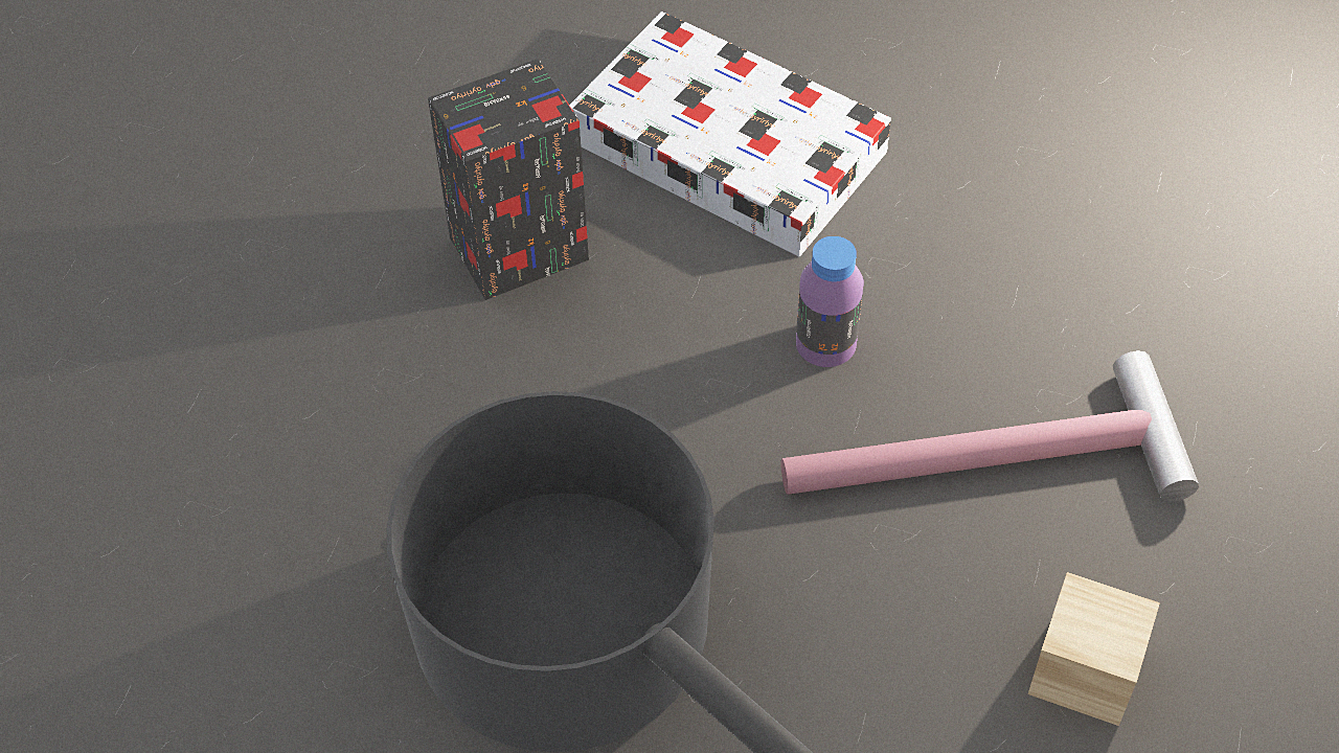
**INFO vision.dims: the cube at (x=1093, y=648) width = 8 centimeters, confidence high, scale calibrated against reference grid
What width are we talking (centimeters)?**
8 centimeters

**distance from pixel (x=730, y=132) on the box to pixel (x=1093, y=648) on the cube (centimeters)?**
68.8 centimeters

